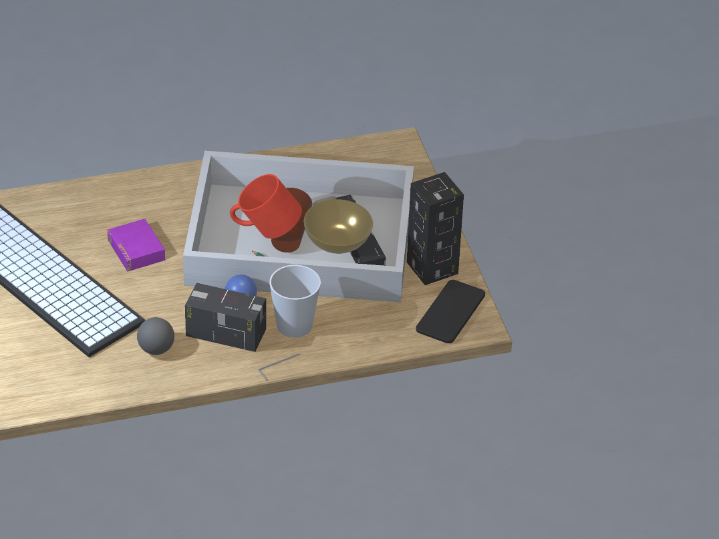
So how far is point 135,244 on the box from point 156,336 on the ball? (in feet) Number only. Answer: 0.9
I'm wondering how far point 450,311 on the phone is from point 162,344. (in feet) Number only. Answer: 1.7
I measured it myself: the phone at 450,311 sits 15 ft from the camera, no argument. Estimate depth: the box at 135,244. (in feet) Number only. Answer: 15.3
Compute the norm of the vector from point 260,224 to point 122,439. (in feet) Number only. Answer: 2.5
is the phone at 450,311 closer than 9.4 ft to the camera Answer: No
